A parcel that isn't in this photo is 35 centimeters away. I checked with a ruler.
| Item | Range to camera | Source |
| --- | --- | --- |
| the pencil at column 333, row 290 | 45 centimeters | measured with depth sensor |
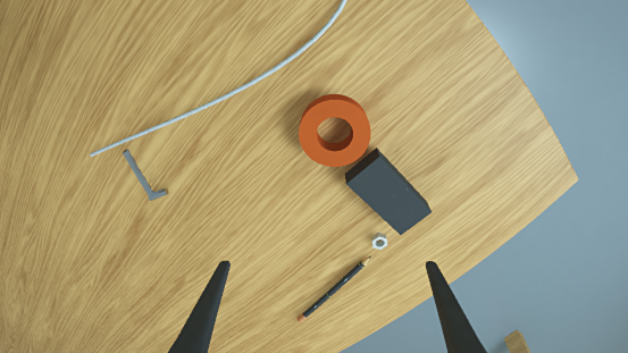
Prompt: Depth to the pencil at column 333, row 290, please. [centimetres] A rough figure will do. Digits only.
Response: 45

